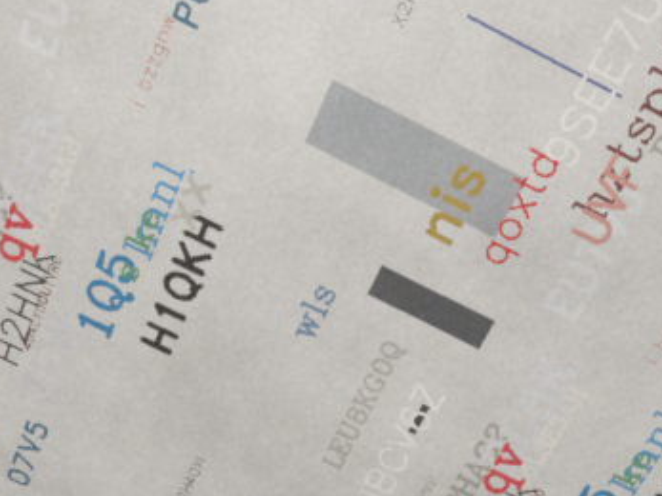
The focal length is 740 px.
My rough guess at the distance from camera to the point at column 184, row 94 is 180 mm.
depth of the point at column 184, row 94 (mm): 205
